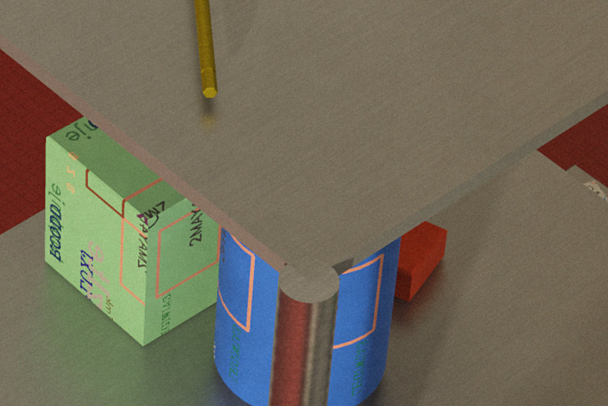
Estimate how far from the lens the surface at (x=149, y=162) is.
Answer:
1043 mm
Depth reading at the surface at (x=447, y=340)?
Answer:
1308 mm
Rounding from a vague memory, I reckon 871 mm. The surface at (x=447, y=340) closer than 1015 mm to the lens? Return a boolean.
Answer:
False
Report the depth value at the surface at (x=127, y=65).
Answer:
1070 mm
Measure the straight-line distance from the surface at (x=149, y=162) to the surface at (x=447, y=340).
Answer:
296 mm
